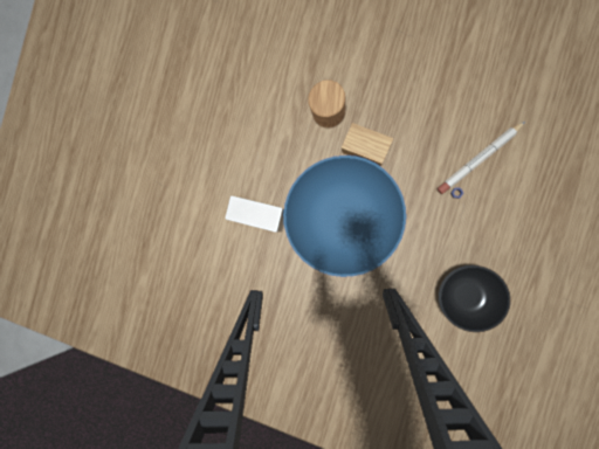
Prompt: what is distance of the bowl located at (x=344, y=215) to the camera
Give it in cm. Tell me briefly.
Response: The bowl located at (x=344, y=215) sits 42.7 cm from the camera.

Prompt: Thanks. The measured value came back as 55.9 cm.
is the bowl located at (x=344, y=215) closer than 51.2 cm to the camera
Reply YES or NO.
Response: NO.

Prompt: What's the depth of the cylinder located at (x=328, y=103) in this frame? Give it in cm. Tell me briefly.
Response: Along the camera's viewing axis, the cylinder located at (x=328, y=103) is 51.5 cm out.

